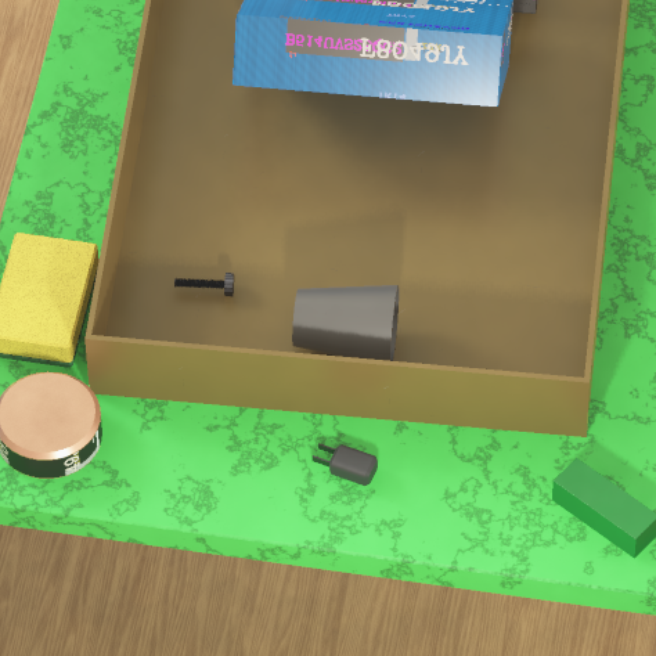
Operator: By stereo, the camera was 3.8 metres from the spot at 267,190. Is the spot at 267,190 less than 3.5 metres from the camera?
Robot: no
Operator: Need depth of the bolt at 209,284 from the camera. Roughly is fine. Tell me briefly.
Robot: The bolt at 209,284 has a depth from the camera of 3.7 metres.
